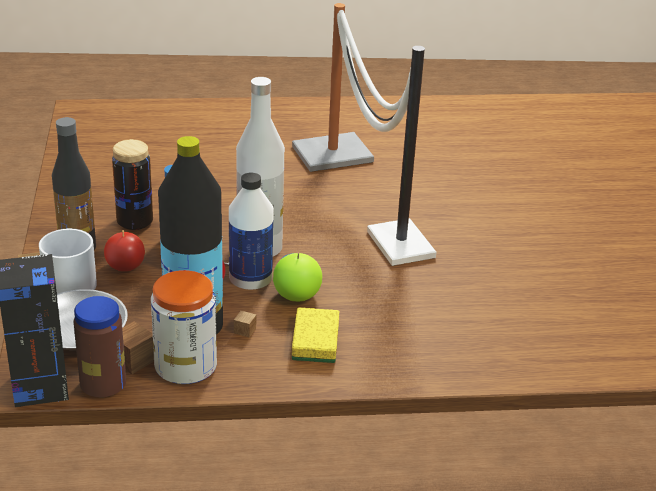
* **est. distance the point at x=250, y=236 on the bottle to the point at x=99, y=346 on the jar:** 0.33 m.
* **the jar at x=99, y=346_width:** 0.06 m.
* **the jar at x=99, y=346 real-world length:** 0.14 m.
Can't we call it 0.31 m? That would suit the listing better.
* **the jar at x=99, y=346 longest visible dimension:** 0.14 m.
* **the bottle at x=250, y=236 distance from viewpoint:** 1.74 m.
